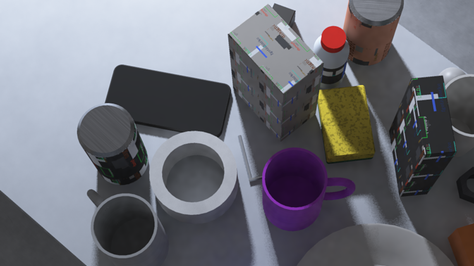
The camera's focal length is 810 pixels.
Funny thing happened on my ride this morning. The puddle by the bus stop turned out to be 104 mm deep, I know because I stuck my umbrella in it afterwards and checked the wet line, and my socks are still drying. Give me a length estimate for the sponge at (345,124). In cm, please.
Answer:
9.7
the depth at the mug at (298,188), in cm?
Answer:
103
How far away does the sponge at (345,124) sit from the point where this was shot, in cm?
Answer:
103.1
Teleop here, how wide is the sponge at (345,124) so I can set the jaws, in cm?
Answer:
6.3
